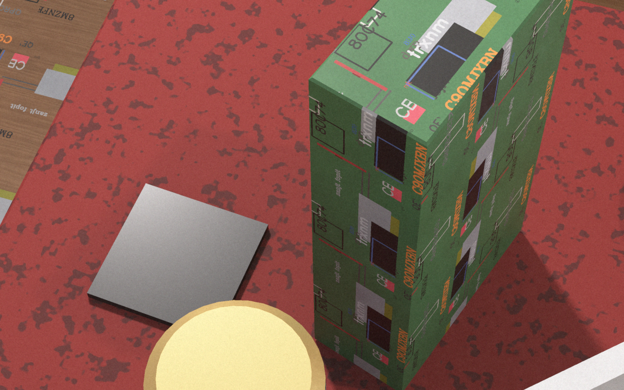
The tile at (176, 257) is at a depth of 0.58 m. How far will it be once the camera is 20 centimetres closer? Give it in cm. 38
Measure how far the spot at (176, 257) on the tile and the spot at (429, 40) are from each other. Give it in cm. 19.7
